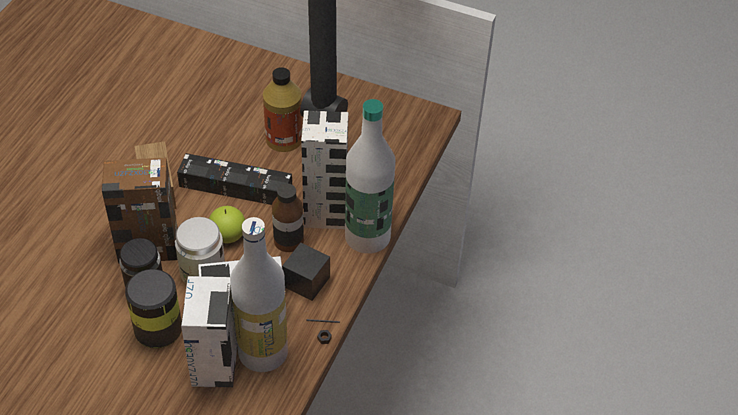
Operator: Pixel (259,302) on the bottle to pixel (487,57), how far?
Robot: 2.5 feet
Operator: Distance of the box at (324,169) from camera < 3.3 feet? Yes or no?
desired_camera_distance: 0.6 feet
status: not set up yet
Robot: No
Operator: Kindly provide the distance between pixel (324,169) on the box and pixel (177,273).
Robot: 1 foot
